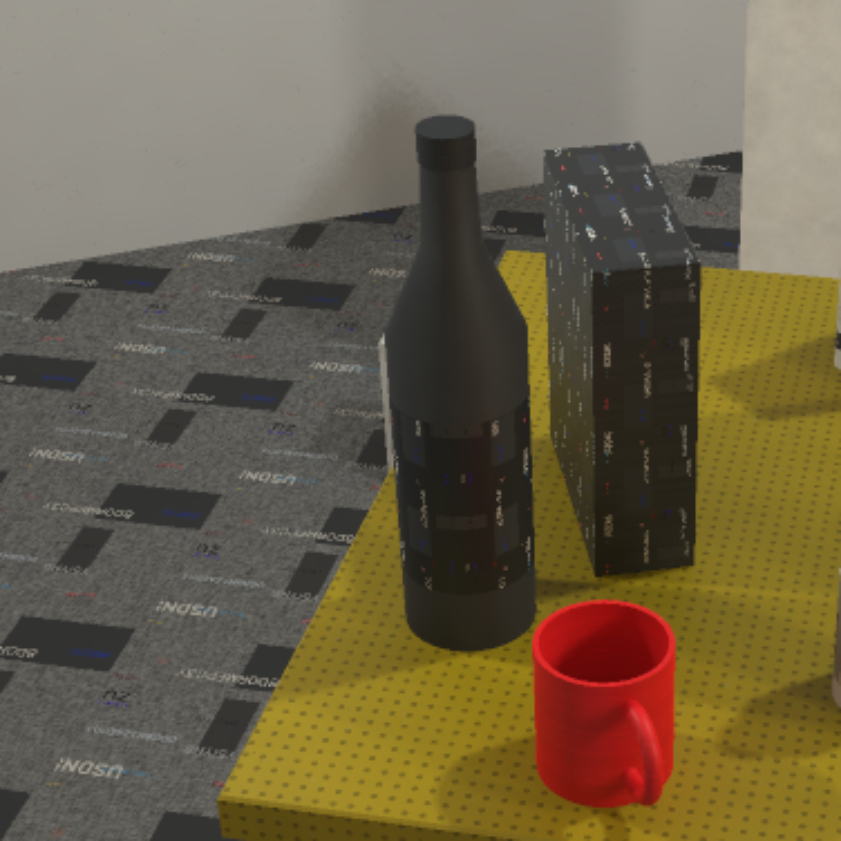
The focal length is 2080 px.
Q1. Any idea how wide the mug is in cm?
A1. 7 centimetres.

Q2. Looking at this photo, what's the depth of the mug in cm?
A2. 103.7 centimetres.

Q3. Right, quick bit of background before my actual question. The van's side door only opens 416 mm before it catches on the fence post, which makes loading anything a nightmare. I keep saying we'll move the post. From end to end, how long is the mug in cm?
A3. 10.6 centimetres.

